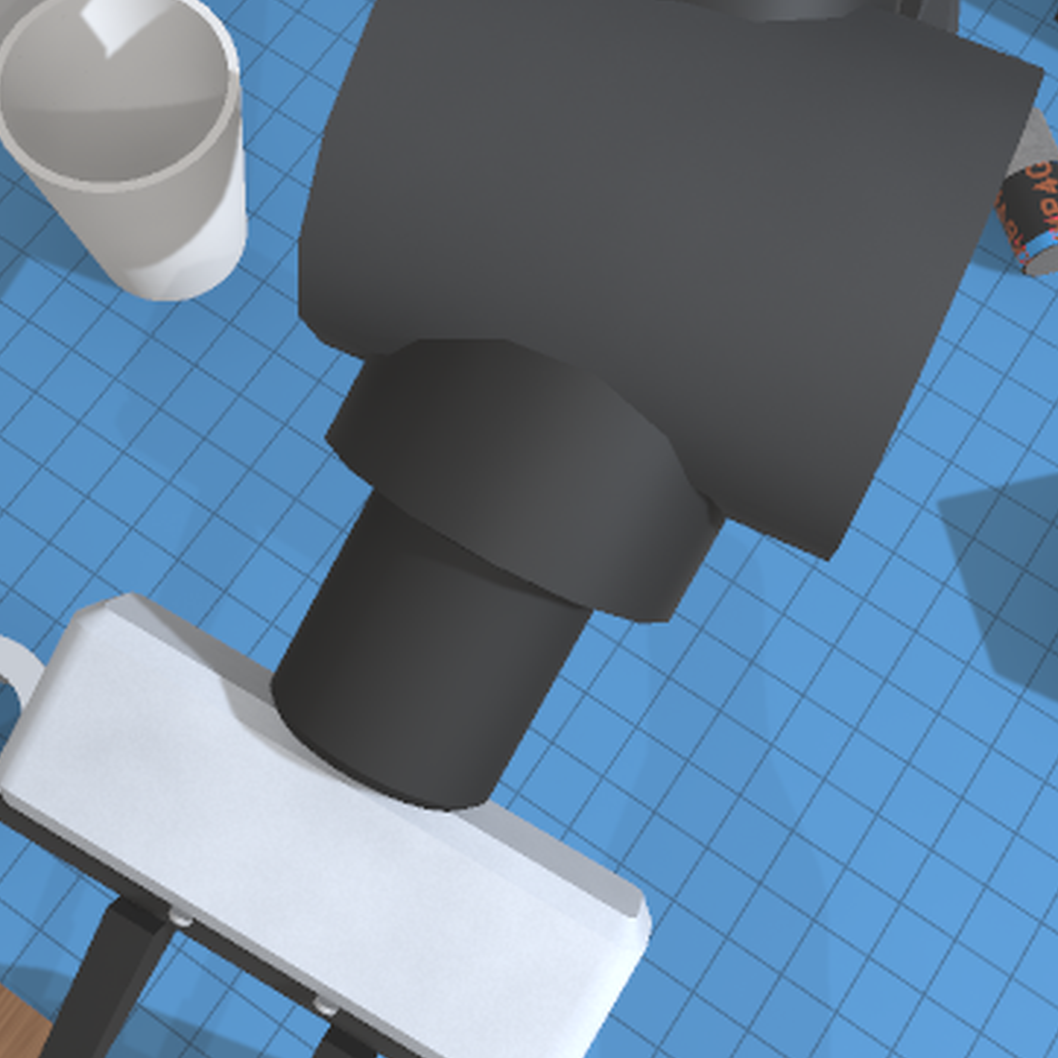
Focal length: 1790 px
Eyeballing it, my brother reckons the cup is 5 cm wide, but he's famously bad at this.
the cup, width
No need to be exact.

Something like 7 cm.

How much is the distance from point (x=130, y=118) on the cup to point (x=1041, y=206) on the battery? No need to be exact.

The distance is about 29 cm.

